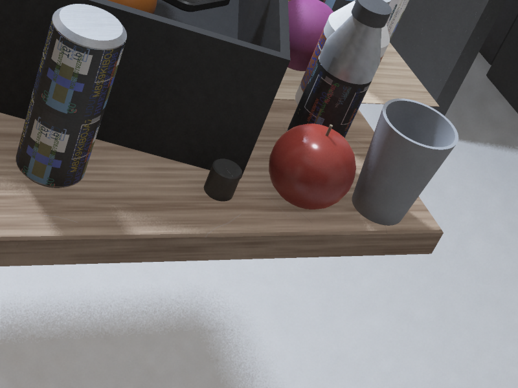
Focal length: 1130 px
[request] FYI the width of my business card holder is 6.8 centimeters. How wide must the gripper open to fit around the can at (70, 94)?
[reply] 5.2 centimeters.
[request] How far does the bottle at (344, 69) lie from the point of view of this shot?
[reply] 92 centimeters.
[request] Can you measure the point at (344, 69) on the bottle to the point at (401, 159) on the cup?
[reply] 8.8 centimeters.
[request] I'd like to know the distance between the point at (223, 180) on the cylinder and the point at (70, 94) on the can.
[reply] 15.4 centimeters.
